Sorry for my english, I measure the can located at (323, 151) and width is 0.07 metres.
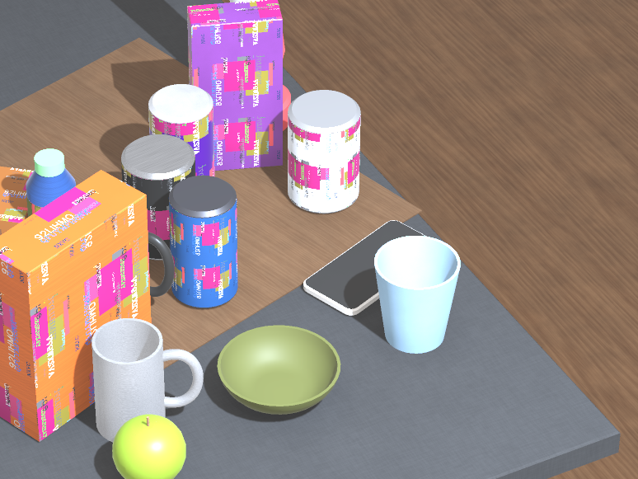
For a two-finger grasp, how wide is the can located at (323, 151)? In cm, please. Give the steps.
Actual size ≈ 7.0 cm (from the question)
There's nothing to calculate: the width is 7.0 cm.
